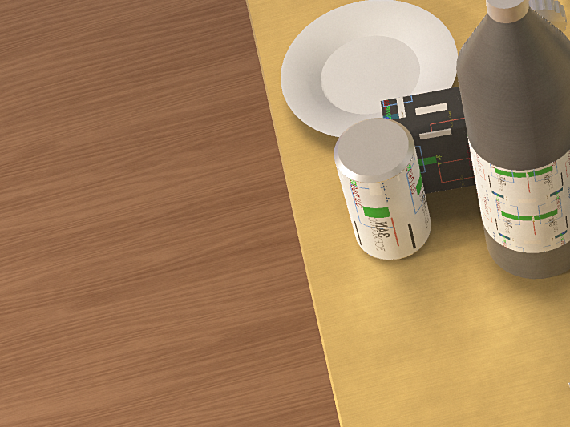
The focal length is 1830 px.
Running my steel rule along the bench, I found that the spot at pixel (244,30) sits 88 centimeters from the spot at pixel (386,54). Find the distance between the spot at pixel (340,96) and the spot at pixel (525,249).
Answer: around 19 centimeters
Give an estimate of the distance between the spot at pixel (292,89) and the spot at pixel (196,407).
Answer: around 67 centimeters
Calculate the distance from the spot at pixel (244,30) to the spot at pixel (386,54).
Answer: 88 centimeters
